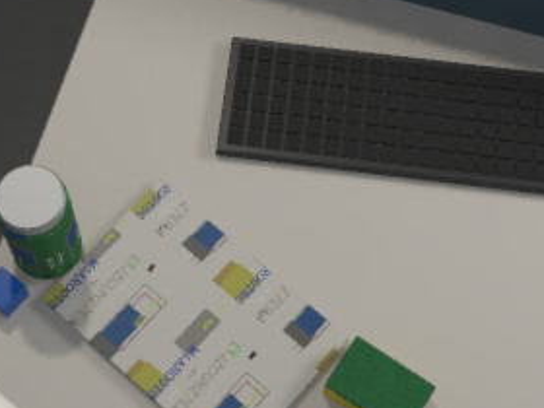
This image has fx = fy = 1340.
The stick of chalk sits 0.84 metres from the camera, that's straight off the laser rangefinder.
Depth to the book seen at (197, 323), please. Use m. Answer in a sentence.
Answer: The range from the camera to the book seen at (197, 323) is 1.26 metres.
